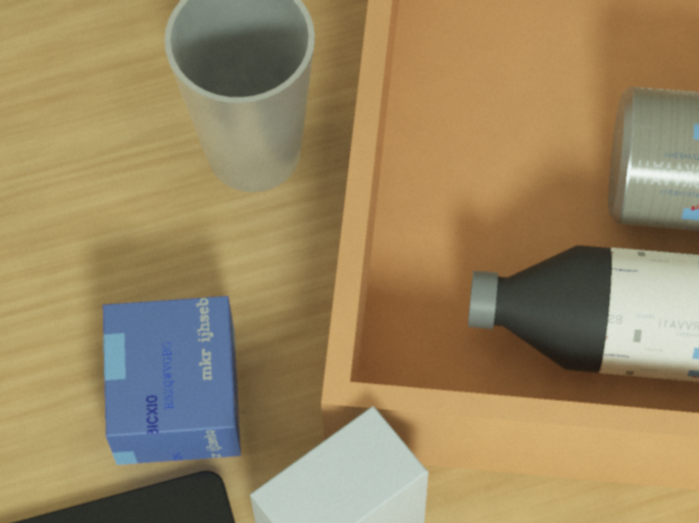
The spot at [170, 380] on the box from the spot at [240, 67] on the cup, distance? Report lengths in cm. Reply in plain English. It's about 18.9 cm.
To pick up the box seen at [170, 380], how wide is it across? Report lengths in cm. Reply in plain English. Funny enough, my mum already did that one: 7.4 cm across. 7.4 cm, going by the figure you gave.
